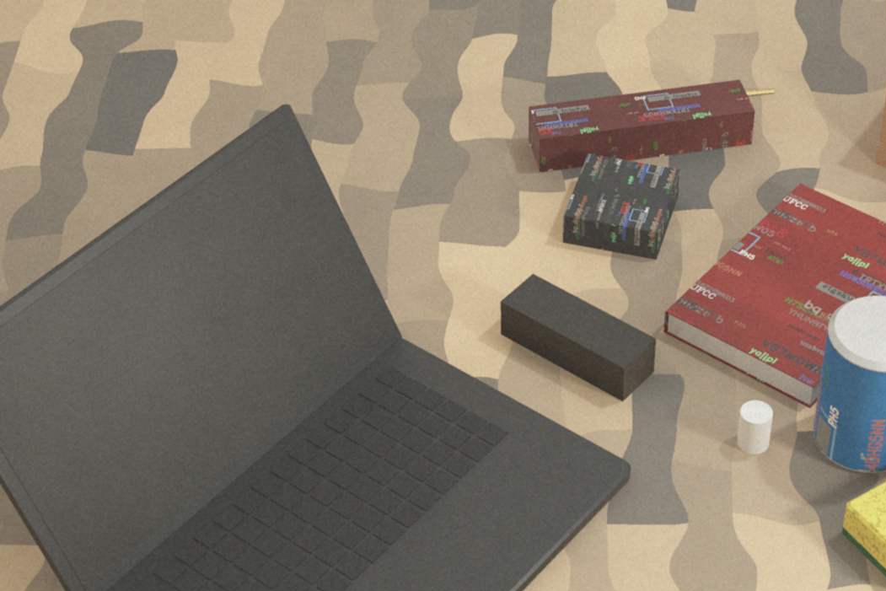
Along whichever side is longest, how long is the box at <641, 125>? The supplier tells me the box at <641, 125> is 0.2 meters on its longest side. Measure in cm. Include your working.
True span ≈ 20.0 cm (as stated)
There's nothing to calculate: the length is 20.0 cm.
